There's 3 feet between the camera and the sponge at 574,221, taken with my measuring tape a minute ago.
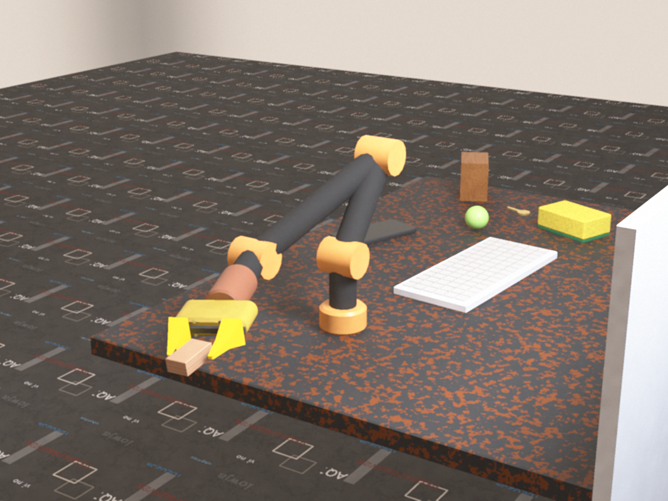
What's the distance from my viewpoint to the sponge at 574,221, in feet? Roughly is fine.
3 feet
